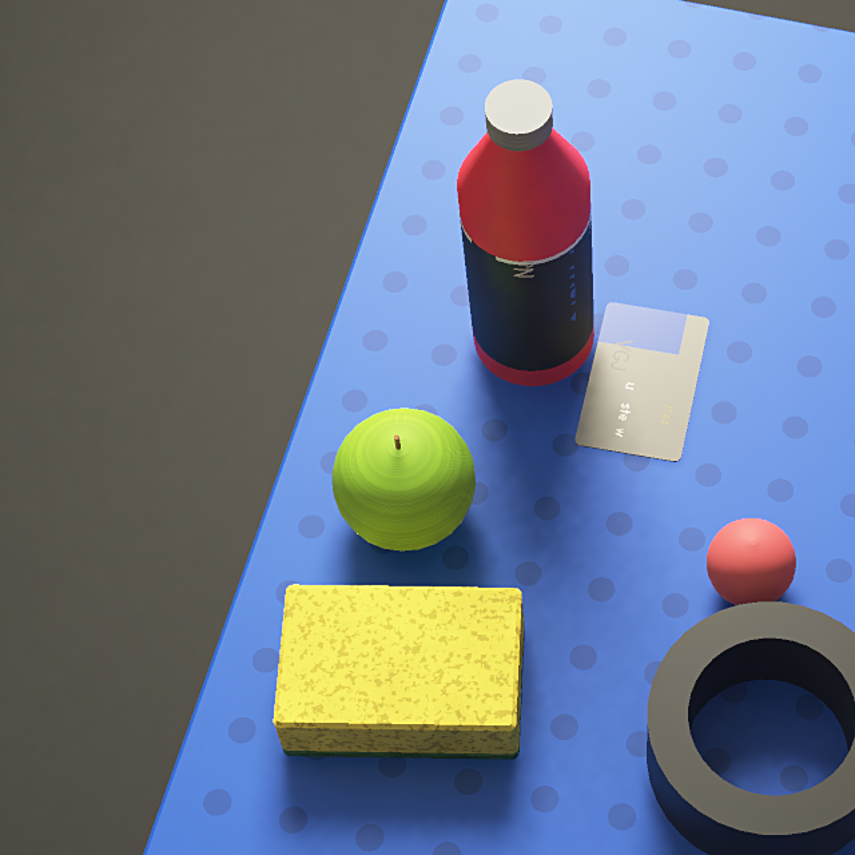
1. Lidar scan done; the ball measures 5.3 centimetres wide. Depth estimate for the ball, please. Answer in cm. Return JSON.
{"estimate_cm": 141.3}
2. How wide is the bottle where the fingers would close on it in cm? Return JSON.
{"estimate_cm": 7.7}
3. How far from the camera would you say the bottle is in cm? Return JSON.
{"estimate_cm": 138.6}
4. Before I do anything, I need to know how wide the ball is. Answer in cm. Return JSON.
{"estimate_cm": 5.3}
